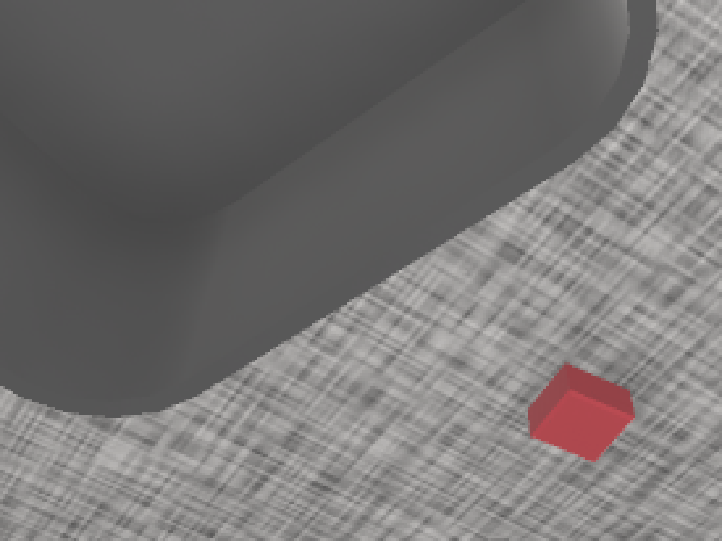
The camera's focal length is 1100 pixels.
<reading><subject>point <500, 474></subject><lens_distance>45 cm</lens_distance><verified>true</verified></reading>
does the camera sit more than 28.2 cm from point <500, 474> yes
